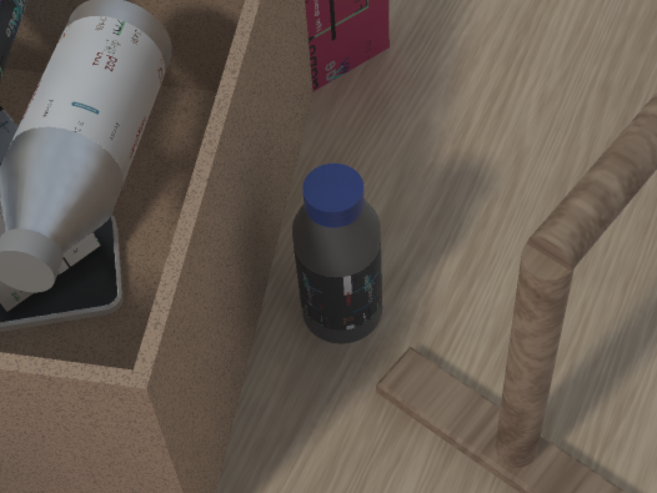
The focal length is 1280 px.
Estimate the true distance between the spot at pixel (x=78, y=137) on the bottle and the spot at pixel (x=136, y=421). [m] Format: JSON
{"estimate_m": 0.15}
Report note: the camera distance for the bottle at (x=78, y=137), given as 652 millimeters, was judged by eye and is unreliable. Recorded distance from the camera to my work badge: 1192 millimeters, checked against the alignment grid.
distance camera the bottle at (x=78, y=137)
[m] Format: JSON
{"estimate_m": 0.605}
